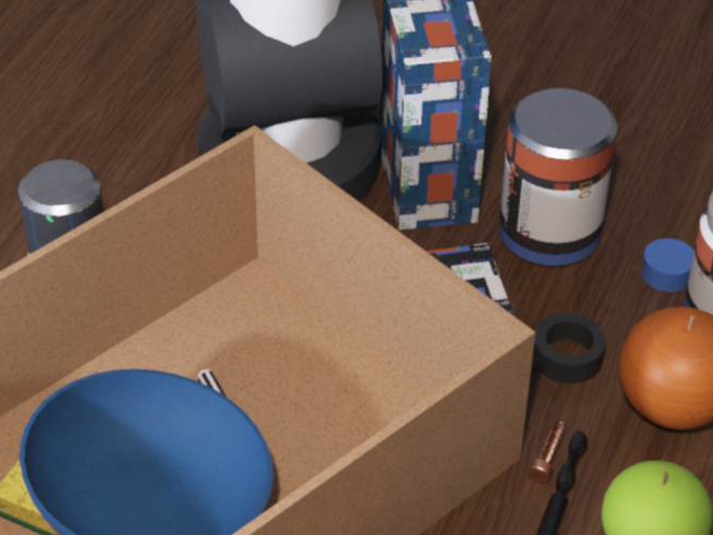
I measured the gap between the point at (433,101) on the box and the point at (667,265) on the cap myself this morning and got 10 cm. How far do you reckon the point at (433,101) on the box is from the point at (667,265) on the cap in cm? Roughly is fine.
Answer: 10 cm
